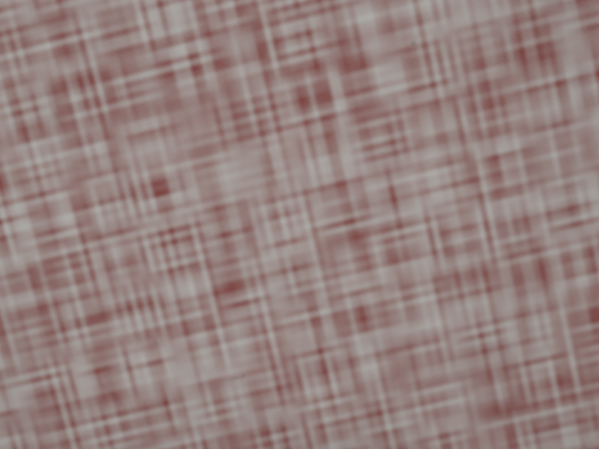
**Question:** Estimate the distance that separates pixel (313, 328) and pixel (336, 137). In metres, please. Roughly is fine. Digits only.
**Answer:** 0.06

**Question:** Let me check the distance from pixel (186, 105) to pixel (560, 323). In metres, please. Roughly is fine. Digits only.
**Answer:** 0.13

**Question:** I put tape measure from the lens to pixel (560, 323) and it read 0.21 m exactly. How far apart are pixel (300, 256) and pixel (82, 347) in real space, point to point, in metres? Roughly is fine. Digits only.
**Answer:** 0.07

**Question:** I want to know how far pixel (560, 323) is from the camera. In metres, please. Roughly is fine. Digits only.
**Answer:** 0.21

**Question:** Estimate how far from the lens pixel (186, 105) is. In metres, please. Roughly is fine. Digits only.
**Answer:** 0.19

